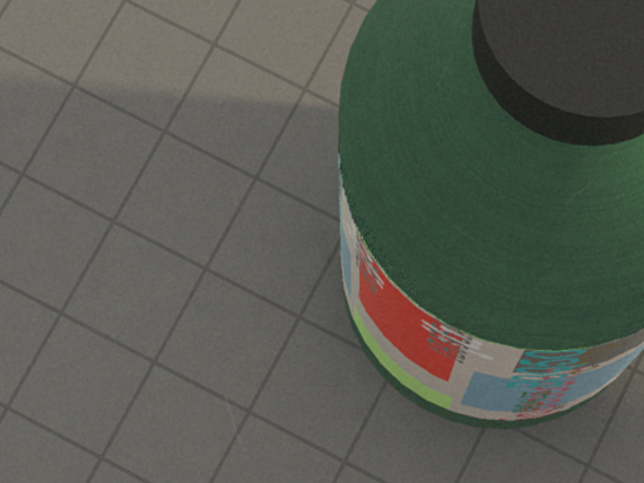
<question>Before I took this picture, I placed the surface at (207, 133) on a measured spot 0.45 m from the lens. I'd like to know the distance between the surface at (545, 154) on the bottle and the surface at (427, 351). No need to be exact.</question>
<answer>0.09 m.</answer>
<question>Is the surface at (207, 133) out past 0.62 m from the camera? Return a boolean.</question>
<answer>False</answer>
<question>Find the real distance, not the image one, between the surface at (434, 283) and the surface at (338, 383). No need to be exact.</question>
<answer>0.13 m.</answer>
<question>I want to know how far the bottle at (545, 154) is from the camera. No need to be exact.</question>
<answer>0.28 m.</answer>
